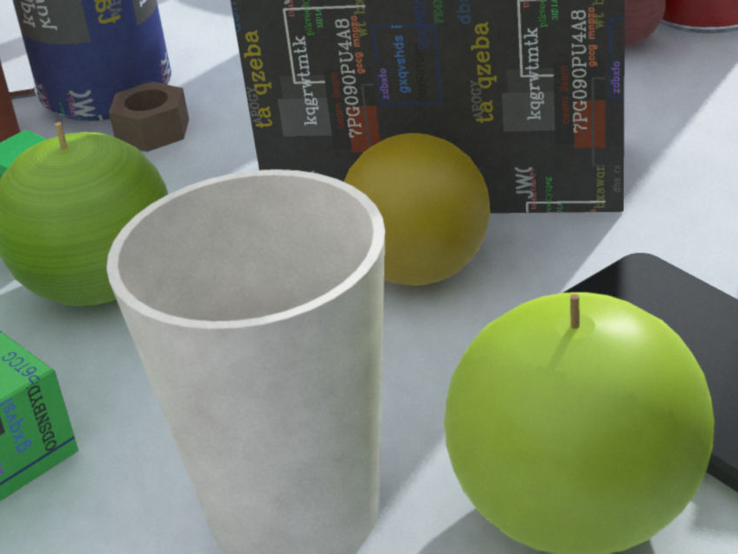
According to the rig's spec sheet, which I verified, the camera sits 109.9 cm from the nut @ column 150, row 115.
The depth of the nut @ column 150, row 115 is 109.9 cm.
